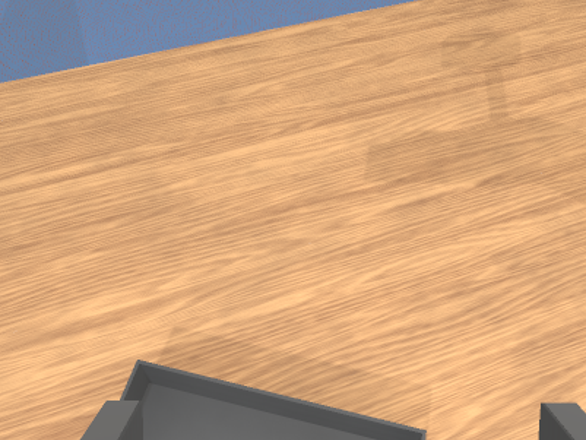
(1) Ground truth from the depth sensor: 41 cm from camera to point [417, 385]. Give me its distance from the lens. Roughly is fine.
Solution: 41 cm
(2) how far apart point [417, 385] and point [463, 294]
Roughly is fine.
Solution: About 8 cm
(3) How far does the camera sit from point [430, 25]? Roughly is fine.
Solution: About 65 cm
